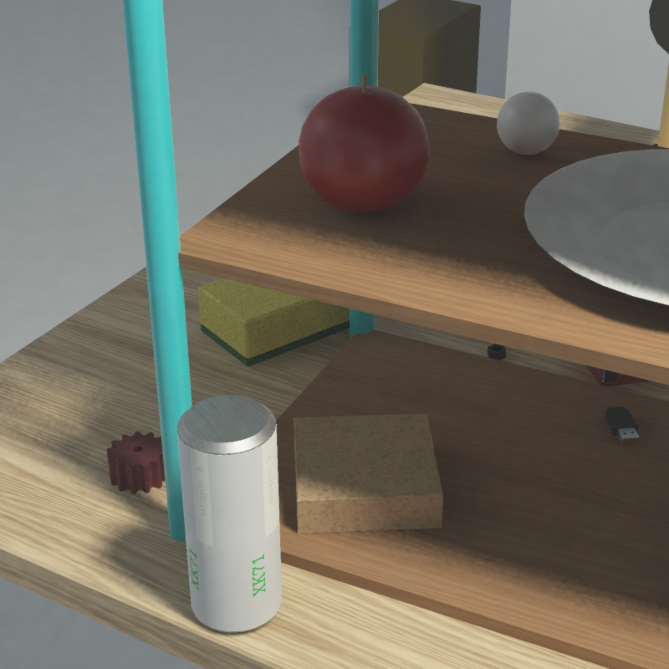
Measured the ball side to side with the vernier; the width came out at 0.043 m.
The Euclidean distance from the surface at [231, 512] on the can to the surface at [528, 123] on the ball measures 0.341 m.
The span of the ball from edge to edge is 0.043 m.
